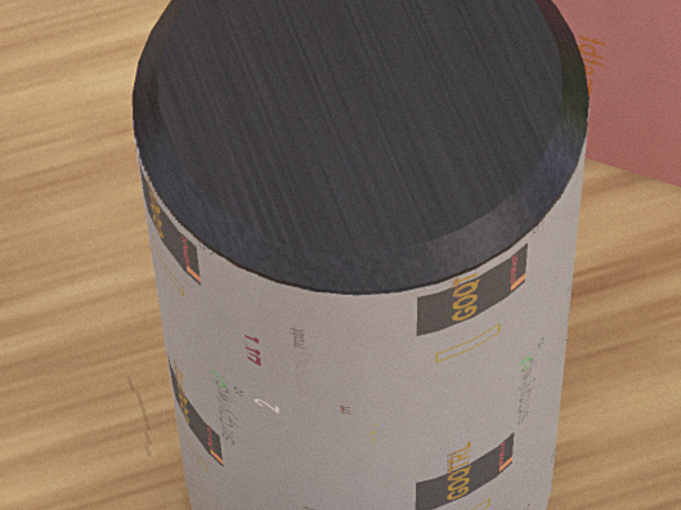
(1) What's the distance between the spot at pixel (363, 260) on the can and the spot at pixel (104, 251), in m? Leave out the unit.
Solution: 0.152
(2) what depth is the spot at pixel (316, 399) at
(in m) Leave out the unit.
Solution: 0.401
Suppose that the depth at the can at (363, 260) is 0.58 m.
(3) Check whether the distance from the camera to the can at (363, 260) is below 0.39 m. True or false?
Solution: False
